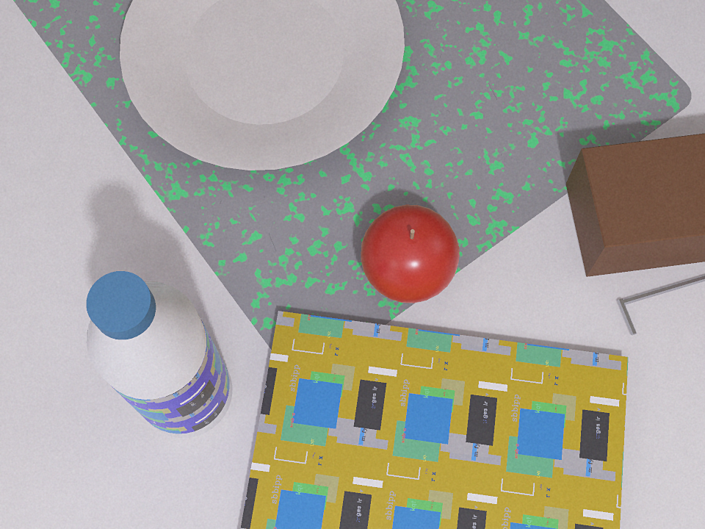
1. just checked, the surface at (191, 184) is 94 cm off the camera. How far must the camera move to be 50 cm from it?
44 cm
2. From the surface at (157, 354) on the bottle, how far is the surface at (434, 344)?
28 cm
